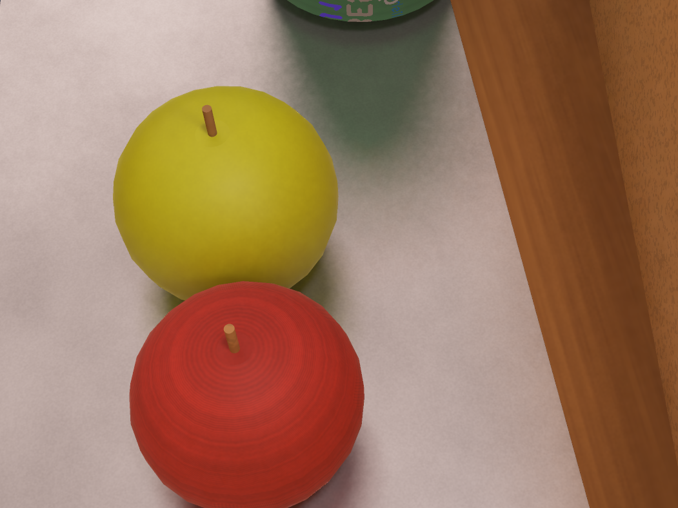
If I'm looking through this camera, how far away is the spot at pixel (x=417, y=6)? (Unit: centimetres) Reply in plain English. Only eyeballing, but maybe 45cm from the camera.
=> Somewhere near 37cm.
